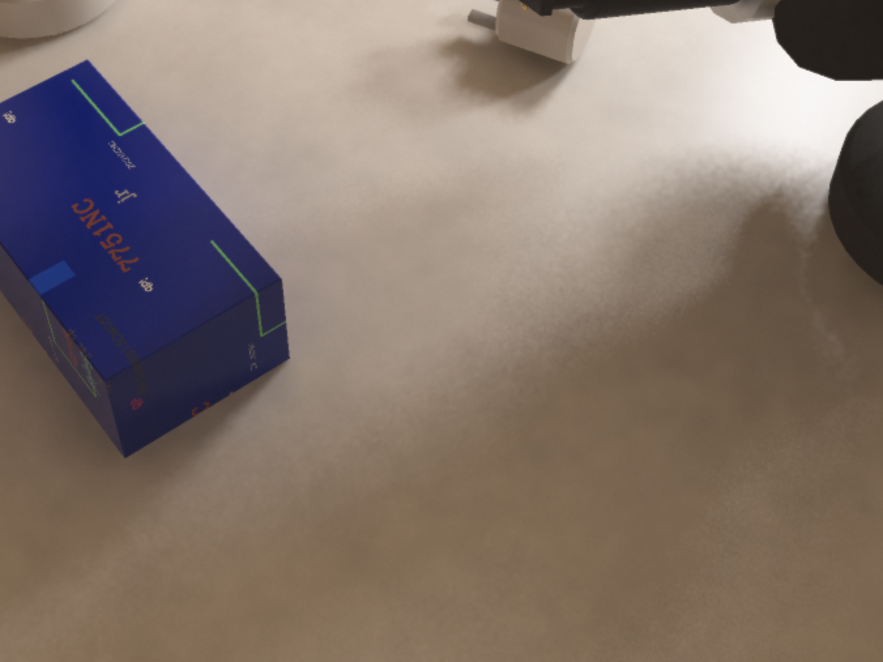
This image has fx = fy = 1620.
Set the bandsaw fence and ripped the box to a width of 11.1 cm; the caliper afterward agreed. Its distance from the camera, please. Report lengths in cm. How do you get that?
Real size = 11.1 cm, as given
Endpoints: (18, 315), (196, 183)
Size in the image = √((196 − 18)² + (315 − 183)²) = 222 px
Depth = focal length × real size ÷ size in the image = 1620 × 11.1 ÷ 222 = 81.0 cm
